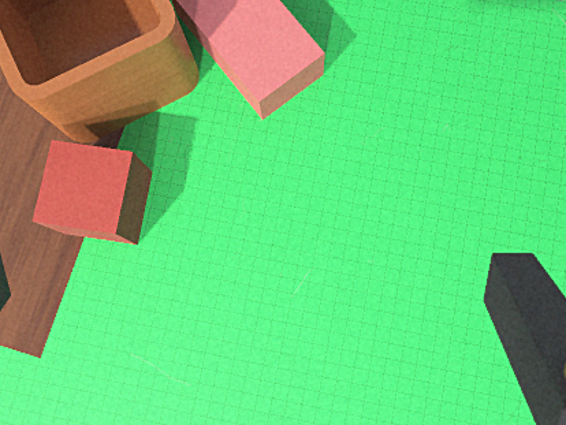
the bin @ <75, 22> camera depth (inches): 15.3
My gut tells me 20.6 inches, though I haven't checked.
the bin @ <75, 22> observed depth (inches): 15.3
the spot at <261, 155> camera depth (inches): 14.7
